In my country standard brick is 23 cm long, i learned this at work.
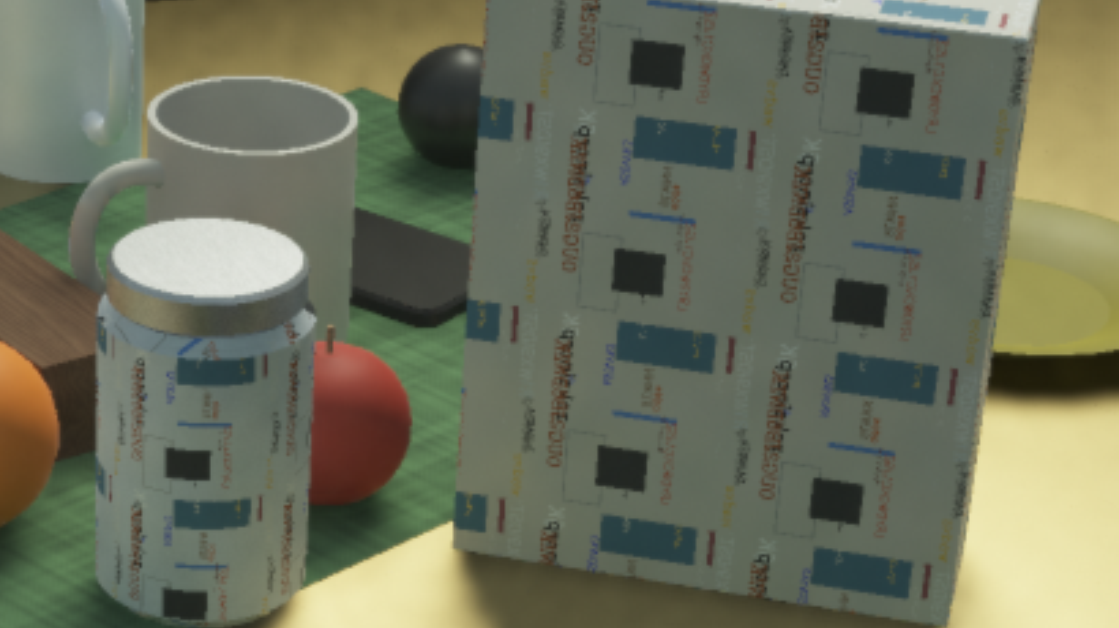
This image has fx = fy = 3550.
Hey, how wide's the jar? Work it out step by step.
Distance from the camera ≈ 116.6 cm
Endpoints: (98, 419), (310, 427)
Apparent span = √((310 - 98)² + (427 - 419)²) = 212 px
Actual span = distance from the camera × apparent span / focal length = 116.6 × 212 / 3550 = 7.0 cm
